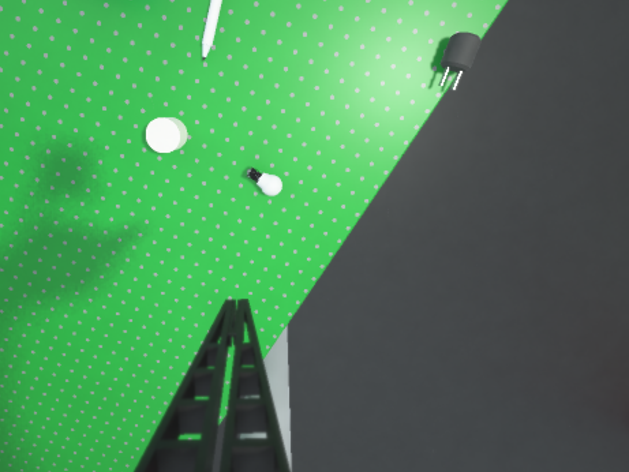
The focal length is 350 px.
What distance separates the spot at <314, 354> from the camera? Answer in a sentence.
It's roughly 59 inches from the lens.
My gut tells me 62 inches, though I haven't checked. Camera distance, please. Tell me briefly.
Approximately 59 inches.
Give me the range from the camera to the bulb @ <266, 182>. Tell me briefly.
Approximately 14.3 inches.
